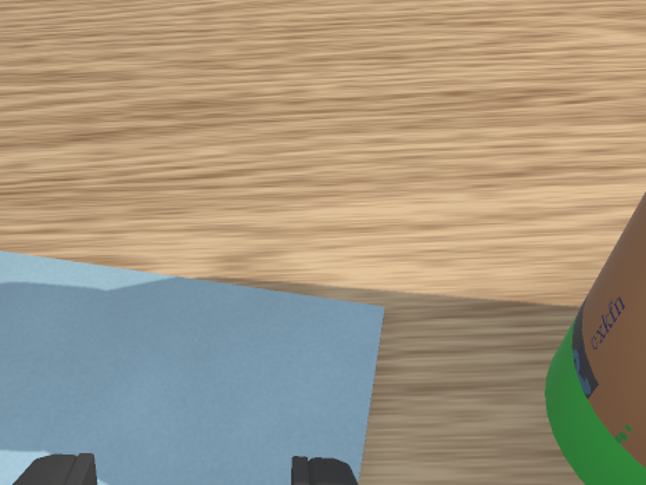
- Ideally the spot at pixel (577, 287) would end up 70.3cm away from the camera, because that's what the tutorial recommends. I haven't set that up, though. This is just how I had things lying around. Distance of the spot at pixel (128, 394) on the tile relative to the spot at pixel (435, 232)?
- About 7cm
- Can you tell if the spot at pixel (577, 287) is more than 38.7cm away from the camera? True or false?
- False
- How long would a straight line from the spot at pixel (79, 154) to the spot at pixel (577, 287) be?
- About 11.7cm
